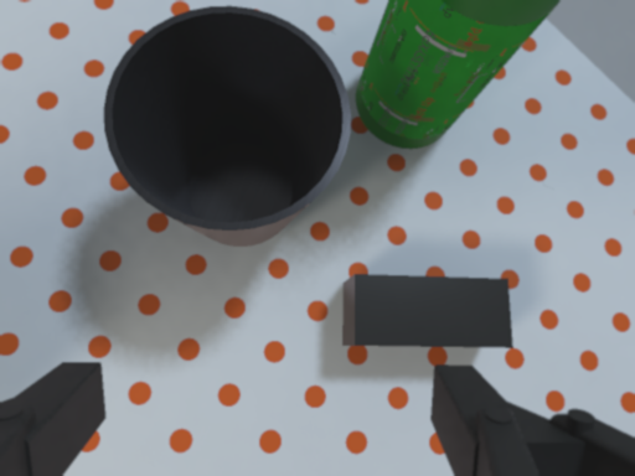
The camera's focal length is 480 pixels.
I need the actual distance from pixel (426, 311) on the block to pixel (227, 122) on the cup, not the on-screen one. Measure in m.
Around 0.14 m
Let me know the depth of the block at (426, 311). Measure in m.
Around 0.231 m
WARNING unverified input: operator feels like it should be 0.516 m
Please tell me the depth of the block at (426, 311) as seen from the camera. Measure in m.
Around 0.231 m
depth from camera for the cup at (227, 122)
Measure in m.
Around 0.252 m
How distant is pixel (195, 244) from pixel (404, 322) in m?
Around 0.118 m
